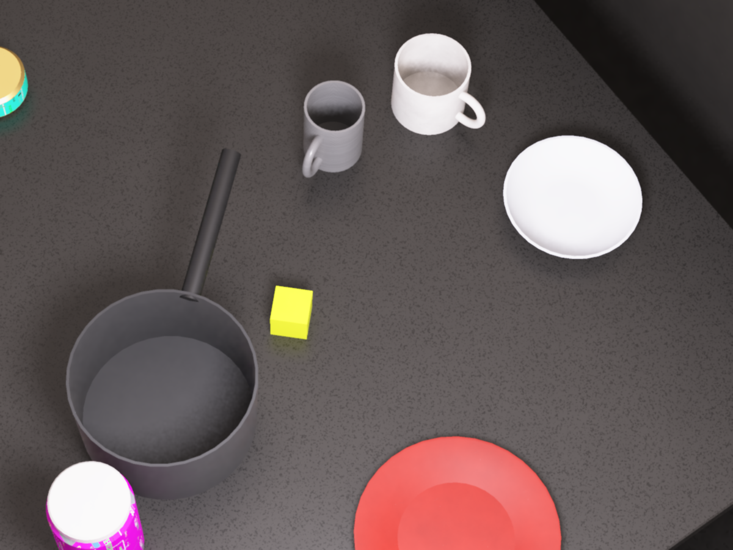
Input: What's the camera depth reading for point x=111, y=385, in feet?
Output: 6.5 feet
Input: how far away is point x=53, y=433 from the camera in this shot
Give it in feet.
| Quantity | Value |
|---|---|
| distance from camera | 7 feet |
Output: 7 feet
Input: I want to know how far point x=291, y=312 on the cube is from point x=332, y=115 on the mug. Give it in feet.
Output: 1 foot
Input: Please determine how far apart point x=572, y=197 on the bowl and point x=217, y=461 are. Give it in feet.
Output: 1.9 feet
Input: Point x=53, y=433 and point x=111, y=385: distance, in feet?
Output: 0.3 feet
